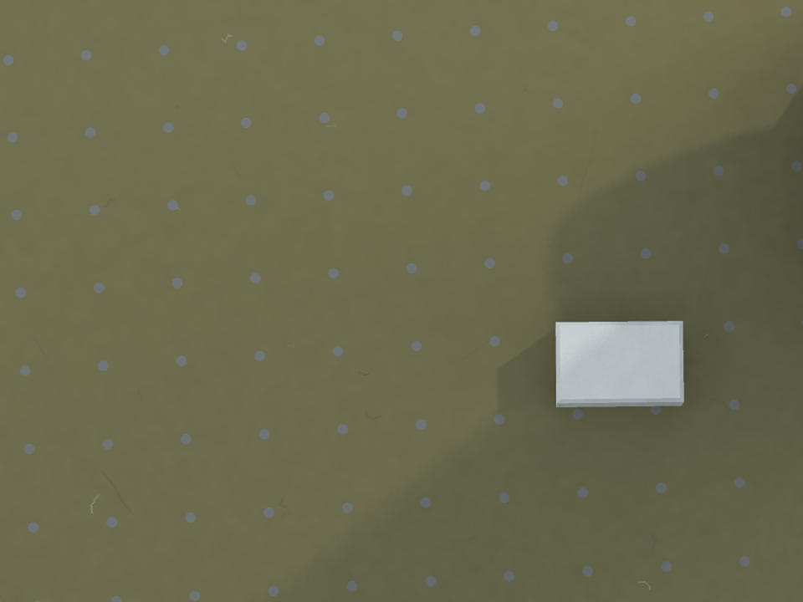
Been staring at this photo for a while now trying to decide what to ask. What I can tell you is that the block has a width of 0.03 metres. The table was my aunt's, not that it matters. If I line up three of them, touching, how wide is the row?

Going by the figure you gave, it's 0.09 metres.

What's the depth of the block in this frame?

That's 1.51 metres.

